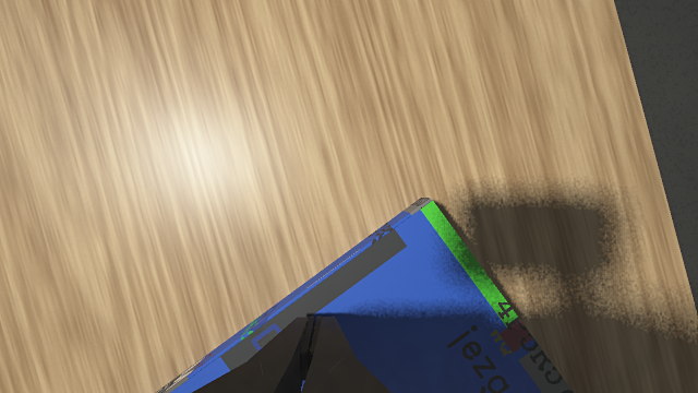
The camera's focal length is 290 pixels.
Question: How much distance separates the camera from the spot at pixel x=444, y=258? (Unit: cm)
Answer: Roughly 9.8 centimeters.

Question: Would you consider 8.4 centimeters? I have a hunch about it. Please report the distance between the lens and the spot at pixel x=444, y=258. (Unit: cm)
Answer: Approximately 9.8 centimeters.

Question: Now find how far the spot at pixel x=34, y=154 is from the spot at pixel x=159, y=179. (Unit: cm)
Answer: They're about 5 centimeters apart.

